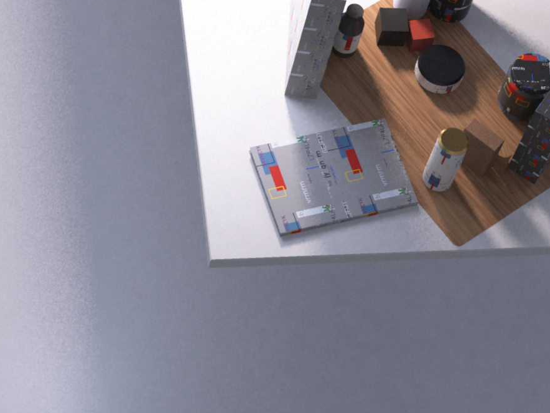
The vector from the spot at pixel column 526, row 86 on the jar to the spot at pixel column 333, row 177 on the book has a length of 1.2 ft.
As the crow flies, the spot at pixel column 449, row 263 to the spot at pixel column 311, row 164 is 3 ft.
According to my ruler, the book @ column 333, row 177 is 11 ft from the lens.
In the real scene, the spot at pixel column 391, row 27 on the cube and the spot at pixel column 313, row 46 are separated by 0.7 ft, point to point.
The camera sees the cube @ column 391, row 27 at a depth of 11.4 ft.
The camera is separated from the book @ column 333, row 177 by 11 ft.
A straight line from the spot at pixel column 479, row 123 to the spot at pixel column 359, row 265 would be 2.7 ft long.
